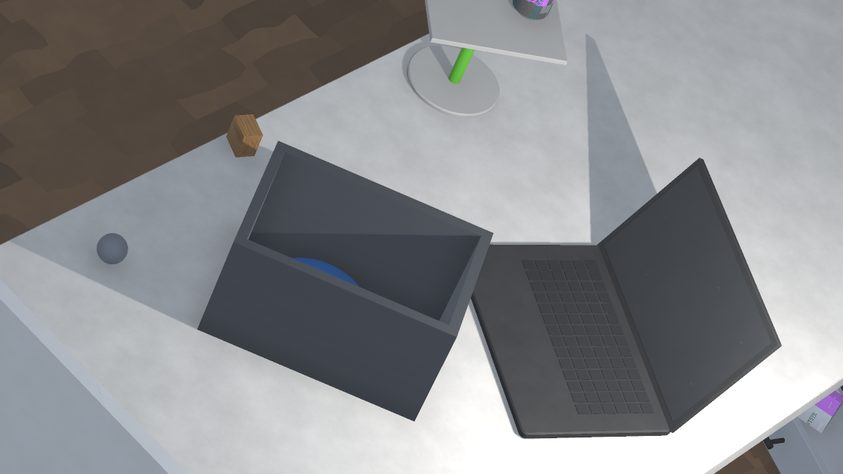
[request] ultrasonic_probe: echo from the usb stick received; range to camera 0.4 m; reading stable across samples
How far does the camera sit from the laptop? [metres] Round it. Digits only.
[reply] 4.4
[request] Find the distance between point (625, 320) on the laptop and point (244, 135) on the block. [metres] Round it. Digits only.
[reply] 0.6
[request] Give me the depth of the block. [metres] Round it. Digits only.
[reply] 4.3
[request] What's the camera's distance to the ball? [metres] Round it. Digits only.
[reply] 4.1
